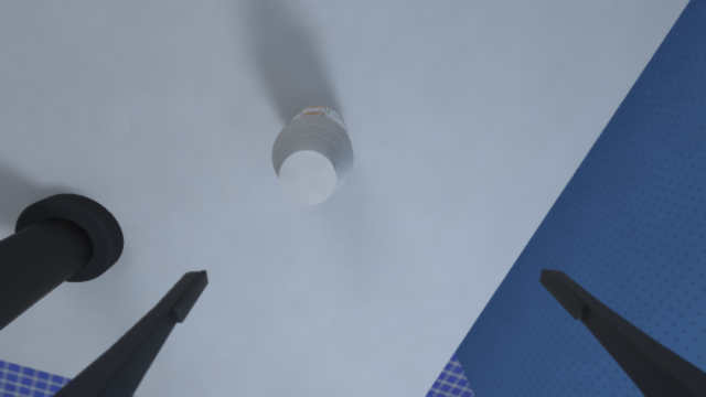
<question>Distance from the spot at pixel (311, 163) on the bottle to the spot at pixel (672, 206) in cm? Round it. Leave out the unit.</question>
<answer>58</answer>
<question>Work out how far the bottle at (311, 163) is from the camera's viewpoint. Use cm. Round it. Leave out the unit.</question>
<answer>18</answer>
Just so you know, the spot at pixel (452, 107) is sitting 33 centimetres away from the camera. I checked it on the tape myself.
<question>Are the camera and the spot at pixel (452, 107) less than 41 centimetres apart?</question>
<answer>yes</answer>
